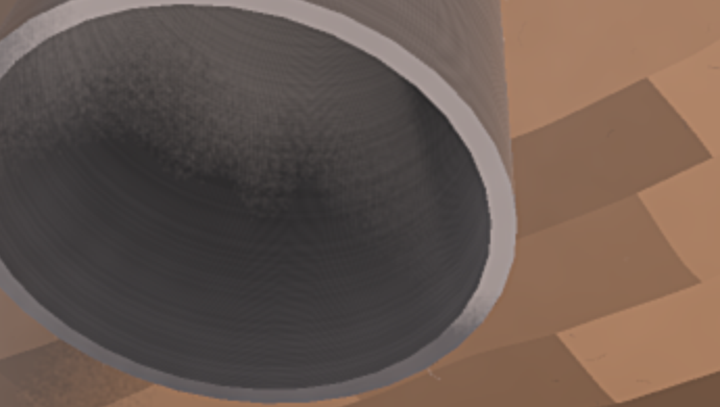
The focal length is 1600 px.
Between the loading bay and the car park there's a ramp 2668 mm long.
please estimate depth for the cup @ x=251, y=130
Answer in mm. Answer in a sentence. Relative to the camera, the cup @ x=251, y=130 sits at a depth of 249 mm.
